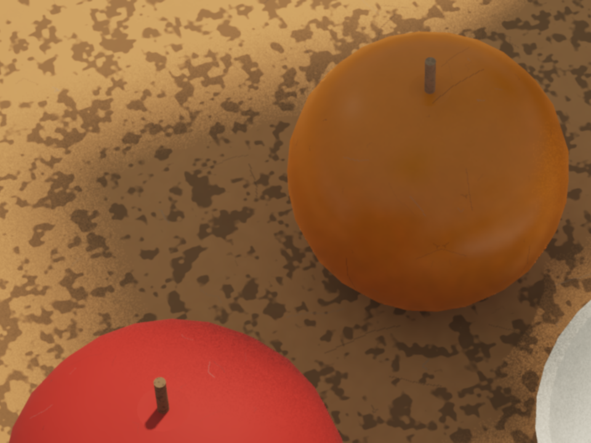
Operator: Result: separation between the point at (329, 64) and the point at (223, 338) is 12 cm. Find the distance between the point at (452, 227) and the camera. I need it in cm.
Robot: Approximately 45.7 cm
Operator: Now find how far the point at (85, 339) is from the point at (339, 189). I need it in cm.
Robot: Approximately 6.7 cm
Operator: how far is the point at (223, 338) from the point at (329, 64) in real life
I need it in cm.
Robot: 12 cm
